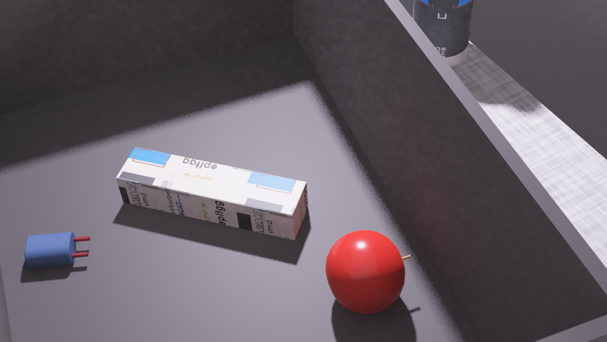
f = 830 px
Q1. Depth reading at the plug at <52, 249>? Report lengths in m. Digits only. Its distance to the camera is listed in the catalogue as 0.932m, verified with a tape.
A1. 0.932

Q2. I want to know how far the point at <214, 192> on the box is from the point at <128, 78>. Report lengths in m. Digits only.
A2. 0.296

